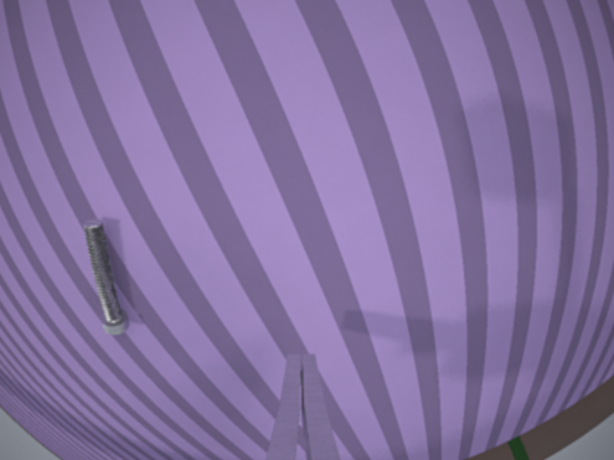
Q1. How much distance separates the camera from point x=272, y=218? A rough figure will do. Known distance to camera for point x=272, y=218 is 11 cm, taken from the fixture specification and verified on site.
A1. 11 cm.

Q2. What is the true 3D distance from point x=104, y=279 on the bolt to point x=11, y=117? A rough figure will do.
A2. 10 cm.

